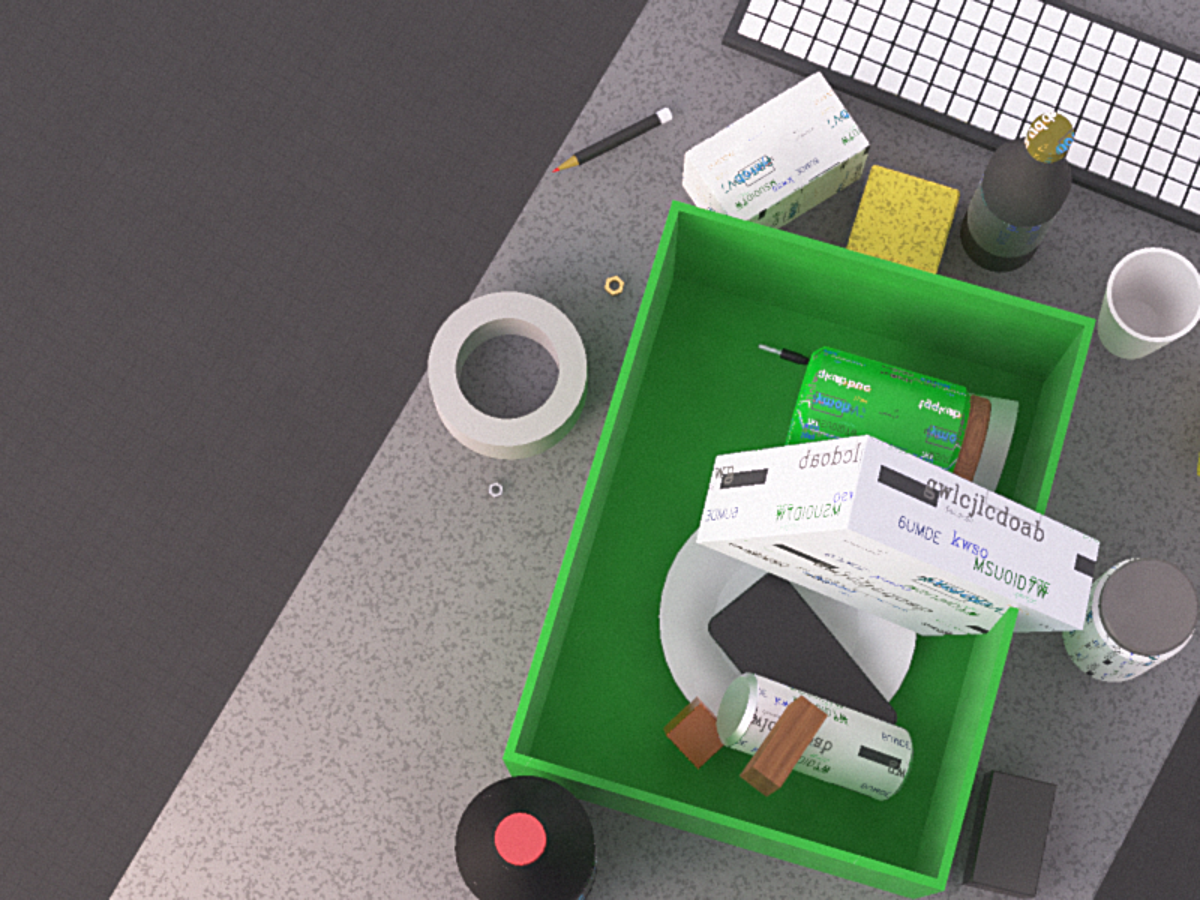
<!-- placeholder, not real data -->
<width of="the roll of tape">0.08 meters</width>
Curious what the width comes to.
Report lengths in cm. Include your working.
Distance ≈ 182.7 cm
Endpoints: (429, 375), (587, 375)
Span in the image = 587 - 429 = 158 px
Focal length ≈ 2510 px
Physical span = distance · span in the image / focal length = 182.7 · 158 / 2510 = 11.5 cm
